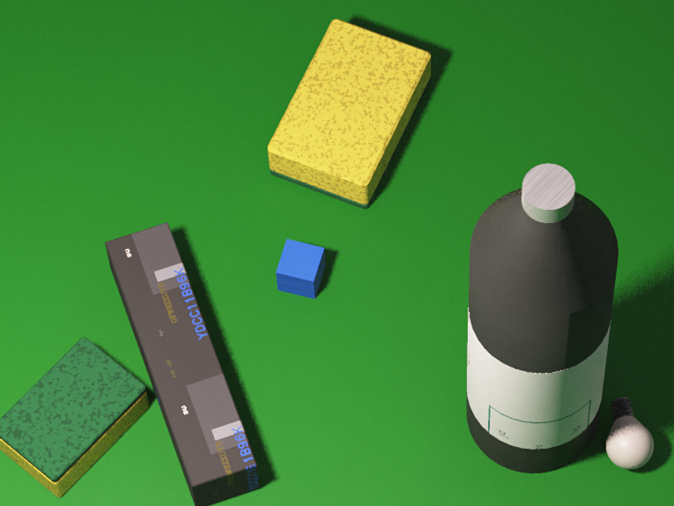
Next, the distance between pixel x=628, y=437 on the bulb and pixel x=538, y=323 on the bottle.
~0.2 metres
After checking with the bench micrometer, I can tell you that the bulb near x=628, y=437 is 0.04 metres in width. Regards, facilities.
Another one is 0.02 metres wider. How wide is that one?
0.06 metres
